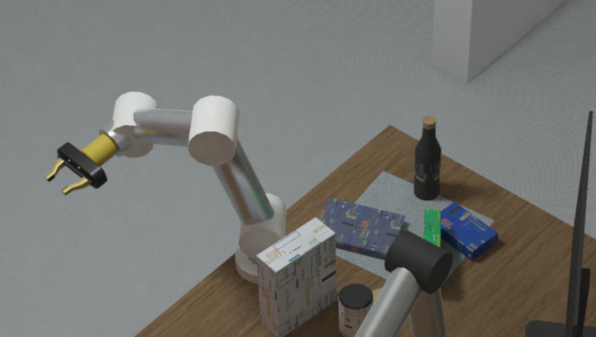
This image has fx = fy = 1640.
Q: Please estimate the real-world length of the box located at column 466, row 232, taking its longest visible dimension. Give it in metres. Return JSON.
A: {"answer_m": 0.14}
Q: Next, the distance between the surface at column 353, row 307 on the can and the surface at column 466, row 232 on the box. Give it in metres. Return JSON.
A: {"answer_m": 0.4}
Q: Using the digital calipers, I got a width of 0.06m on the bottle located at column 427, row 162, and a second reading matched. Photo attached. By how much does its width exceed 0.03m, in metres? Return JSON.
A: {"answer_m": 0.03}
